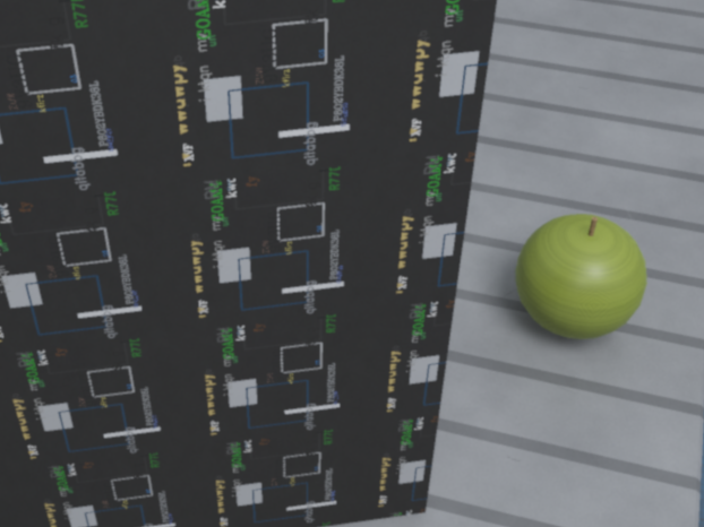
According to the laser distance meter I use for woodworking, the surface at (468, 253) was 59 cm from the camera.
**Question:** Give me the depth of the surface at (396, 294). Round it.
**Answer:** 38 cm.

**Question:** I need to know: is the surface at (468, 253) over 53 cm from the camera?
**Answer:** Yes.

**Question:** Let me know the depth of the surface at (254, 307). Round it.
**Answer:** 37 cm.

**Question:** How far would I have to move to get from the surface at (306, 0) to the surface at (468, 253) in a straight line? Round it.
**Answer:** 32 cm.

